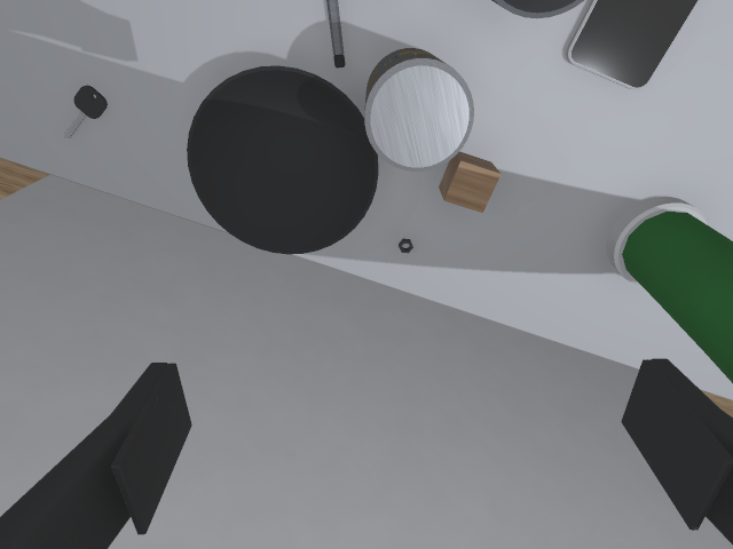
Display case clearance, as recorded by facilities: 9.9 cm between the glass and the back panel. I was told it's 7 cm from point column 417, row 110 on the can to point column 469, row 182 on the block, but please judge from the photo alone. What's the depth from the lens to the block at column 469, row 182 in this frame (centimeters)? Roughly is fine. Its depth is about 41 cm.
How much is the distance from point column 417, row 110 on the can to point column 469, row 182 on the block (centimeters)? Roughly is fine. My estimate is 12 cm.
